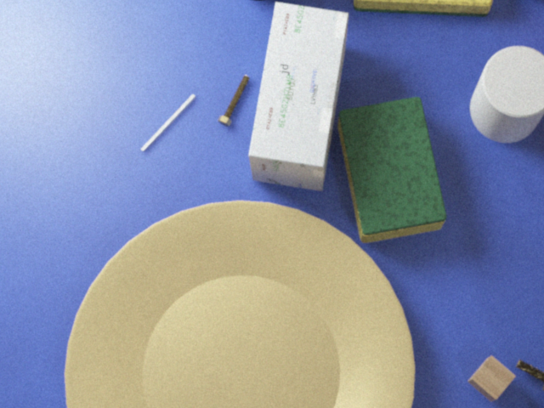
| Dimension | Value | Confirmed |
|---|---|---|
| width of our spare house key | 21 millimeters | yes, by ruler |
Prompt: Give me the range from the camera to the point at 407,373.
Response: 861 millimeters

